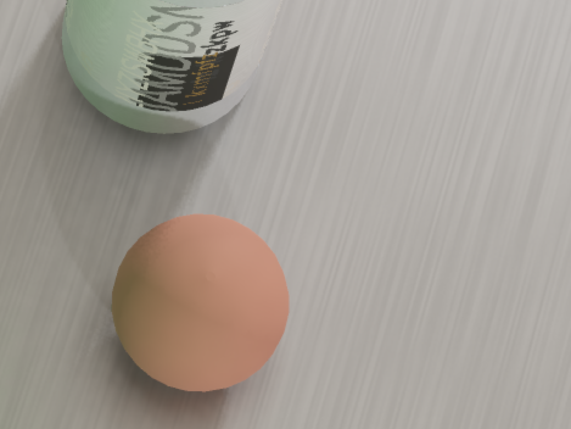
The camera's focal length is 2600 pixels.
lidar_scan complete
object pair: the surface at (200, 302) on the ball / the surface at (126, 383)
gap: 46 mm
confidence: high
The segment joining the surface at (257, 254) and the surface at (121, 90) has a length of 60 mm.
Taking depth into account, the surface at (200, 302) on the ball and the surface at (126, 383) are 46 mm apart.
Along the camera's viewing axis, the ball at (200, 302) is 620 mm out.
